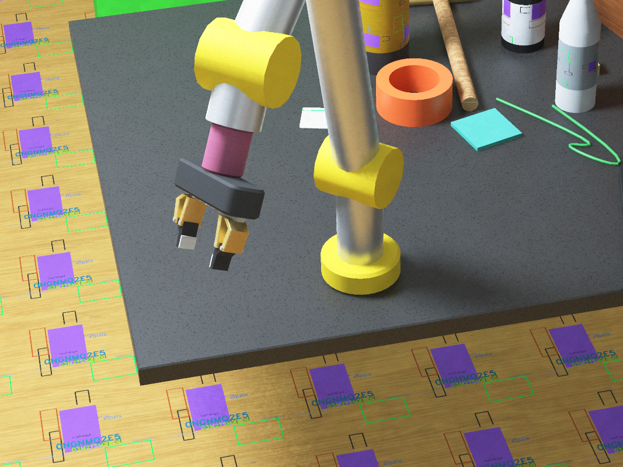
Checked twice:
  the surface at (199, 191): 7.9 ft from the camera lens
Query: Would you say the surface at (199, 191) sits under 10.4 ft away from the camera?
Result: yes
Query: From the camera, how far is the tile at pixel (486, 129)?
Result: 10.6 ft
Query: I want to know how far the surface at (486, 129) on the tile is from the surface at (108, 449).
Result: 3.9 ft
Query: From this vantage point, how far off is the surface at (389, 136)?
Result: 10.6 ft
